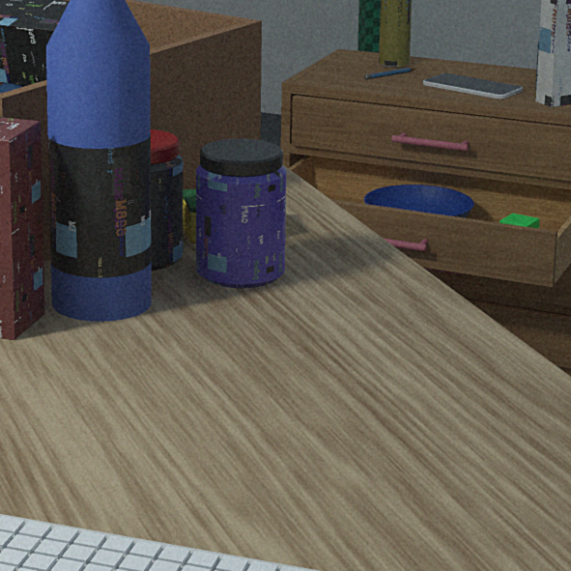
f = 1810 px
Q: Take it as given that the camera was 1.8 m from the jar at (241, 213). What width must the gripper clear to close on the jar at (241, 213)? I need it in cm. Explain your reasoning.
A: Depth = 180.0 cm (your figure)
Edges: (196, 213), (285, 213)
Apparent size = 285 - 196 = 89 px
True size = depth * apparent size / focal length = 180.0 * 89 / 1810 = 8.9 cm
